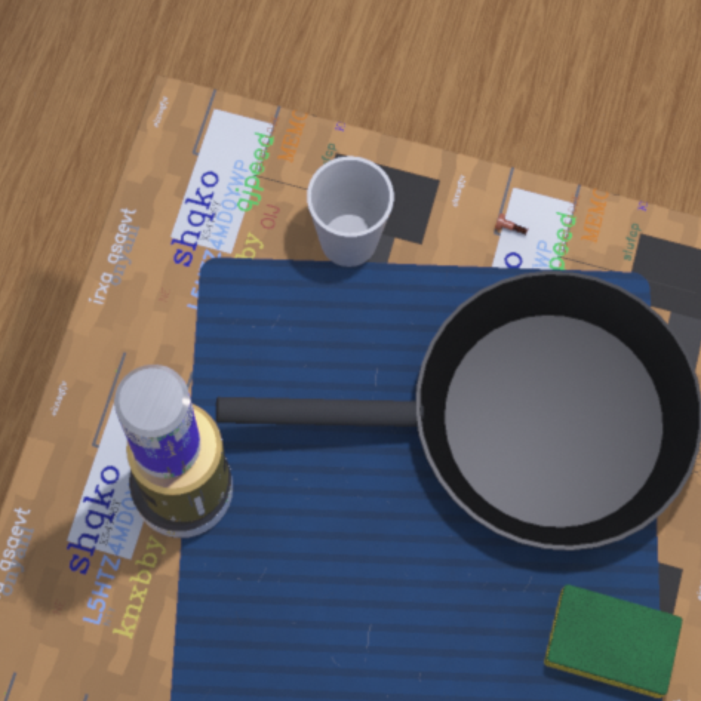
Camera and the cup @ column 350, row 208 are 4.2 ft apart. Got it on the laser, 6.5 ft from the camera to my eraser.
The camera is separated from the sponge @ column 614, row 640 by 3.9 ft.
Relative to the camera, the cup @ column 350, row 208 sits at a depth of 4.2 ft.
